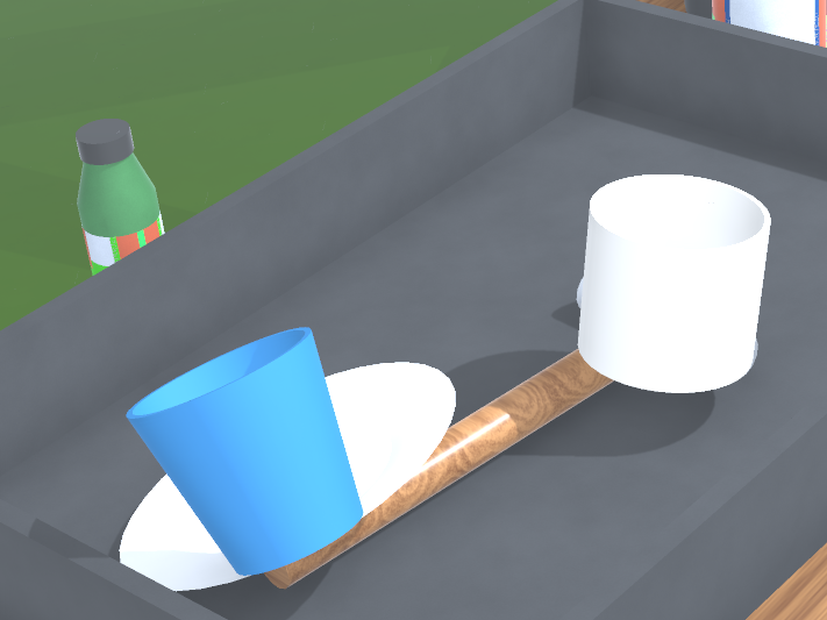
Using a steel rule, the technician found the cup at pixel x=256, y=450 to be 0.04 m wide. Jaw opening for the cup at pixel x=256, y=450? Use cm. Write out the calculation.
Actual span = 4.0 cm (from the question)
Answer: 4.0 cm
